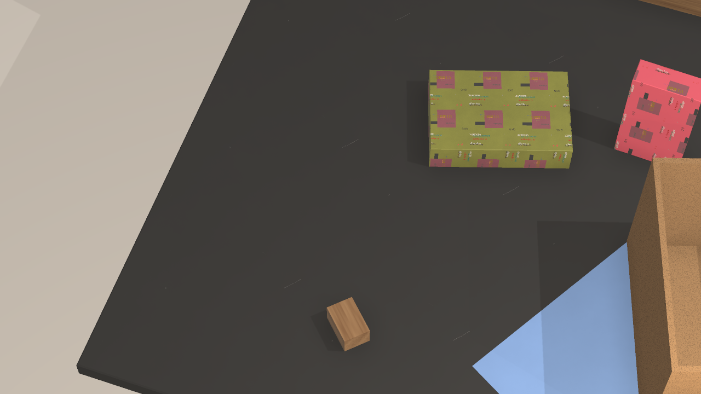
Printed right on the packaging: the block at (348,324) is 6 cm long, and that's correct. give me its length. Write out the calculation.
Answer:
Physical span = 6.0 cm, as given
So the length is 6.0 cm.
